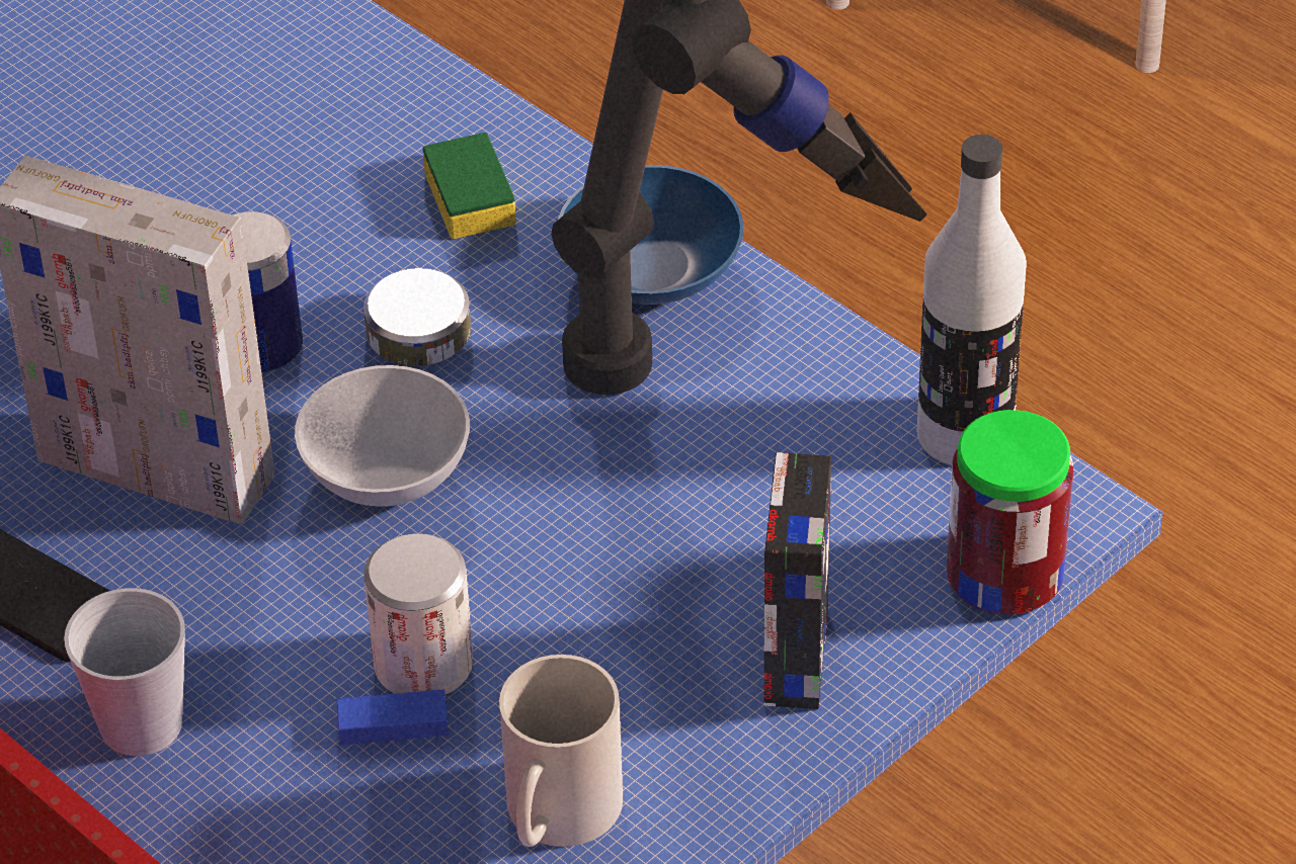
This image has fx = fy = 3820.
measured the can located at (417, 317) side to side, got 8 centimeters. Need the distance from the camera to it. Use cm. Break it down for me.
Physical size = 8.0 cm (given)
Opposite edges: (364, 321), (469, 313)
Apparent size = sqrt((469 - 364)^2 + (321 - 313)^2) = 105 px
Depth = focal length * physical size / apparent size = 3820 * 8.0 / 105 = 291.0 cm
